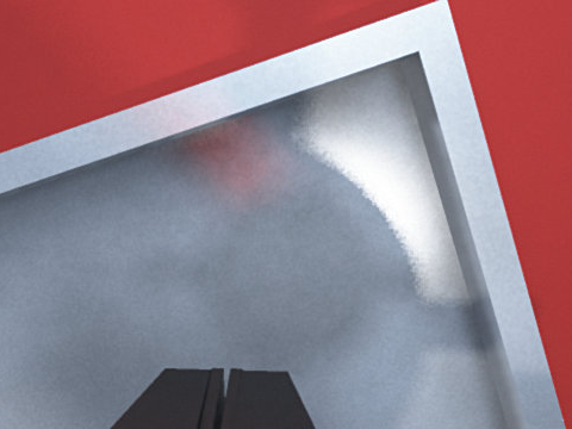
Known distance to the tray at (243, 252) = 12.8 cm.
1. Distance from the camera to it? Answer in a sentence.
The z-distance from the camera to the tray at (243, 252) is 12.8 cm.
